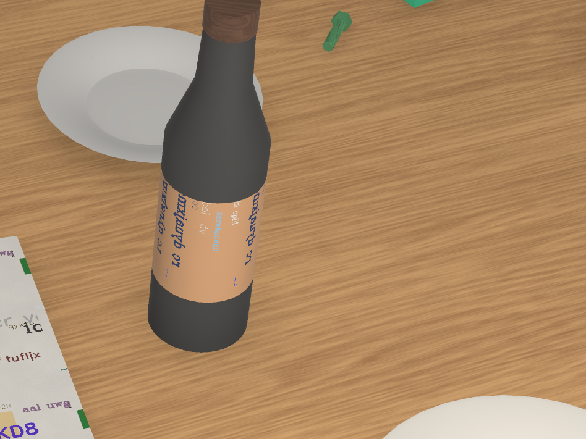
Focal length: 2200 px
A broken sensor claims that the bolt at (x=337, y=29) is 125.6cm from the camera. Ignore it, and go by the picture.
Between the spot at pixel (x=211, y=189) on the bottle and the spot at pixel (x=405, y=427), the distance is 17.4cm.
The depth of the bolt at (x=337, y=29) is 154.5cm.
